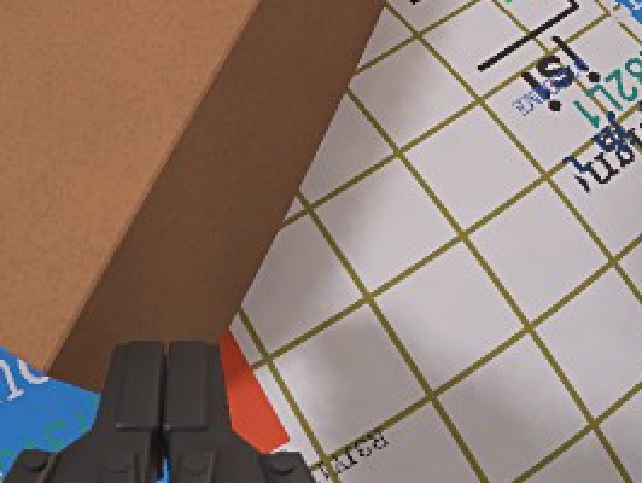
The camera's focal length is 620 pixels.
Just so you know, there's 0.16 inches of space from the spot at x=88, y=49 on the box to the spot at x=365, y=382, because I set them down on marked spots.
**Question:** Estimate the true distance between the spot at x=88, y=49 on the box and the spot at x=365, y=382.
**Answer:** I think there's been a mix-up: it looks like 5.2 inches, not 0.16 inches.

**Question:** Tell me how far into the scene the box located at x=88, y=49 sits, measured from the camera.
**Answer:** About 5.7 inches

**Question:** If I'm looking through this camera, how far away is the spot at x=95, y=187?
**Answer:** About 5.1 inches

